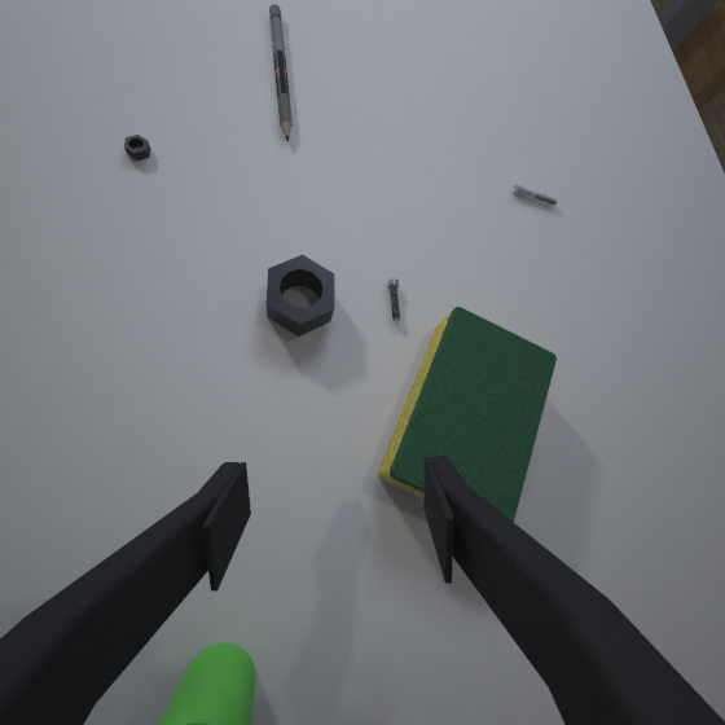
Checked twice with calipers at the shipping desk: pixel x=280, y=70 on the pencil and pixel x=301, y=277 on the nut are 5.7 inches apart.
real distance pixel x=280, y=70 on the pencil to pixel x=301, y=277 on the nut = 5.7 inches
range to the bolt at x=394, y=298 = 8.6 inches
